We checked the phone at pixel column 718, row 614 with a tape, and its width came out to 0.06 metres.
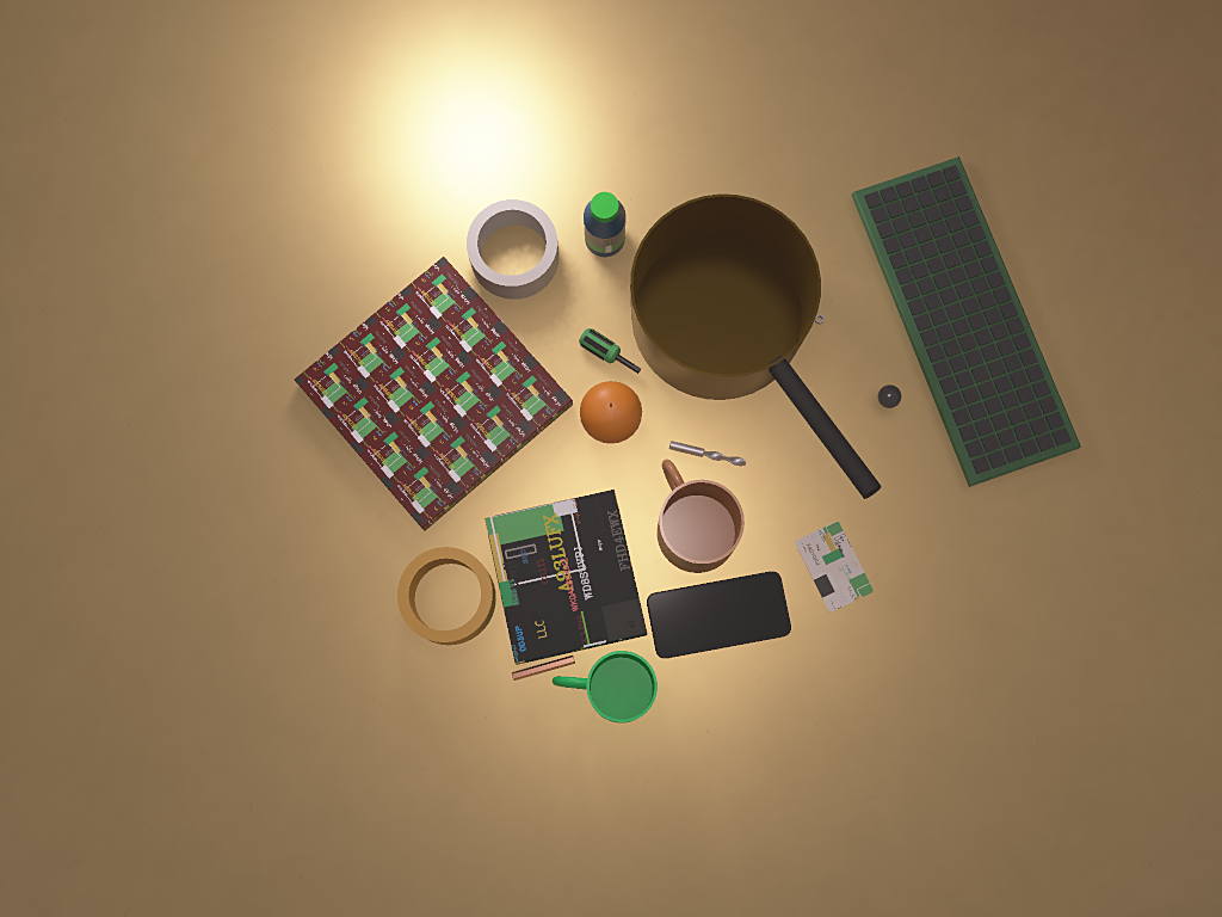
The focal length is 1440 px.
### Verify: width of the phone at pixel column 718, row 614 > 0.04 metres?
Yep.

